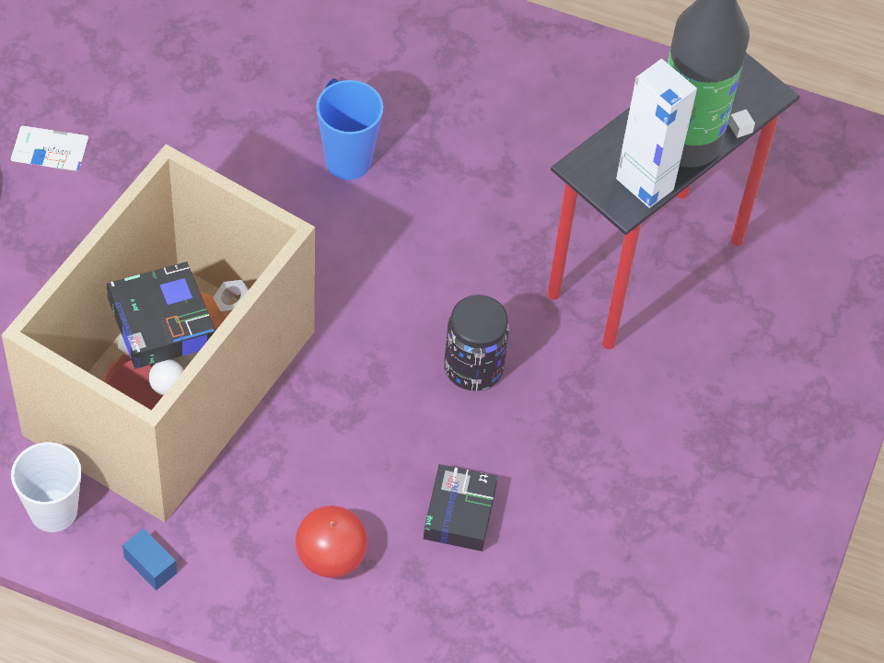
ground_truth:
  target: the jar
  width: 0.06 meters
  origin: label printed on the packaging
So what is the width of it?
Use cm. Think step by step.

Real size = 6.0 cm (as stated)
There's nothing to calculate: the width is 6.0 cm.
